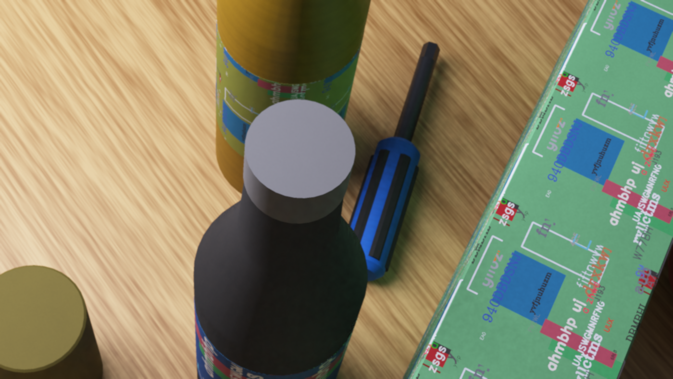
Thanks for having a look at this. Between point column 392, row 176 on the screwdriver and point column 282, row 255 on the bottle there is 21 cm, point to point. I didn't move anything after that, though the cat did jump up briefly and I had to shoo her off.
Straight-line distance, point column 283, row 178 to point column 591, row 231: 10.5 cm.
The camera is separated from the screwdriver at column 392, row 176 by 54.5 cm.
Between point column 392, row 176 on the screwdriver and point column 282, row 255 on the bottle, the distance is 21 cm.
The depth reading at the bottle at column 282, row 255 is 34.1 cm.
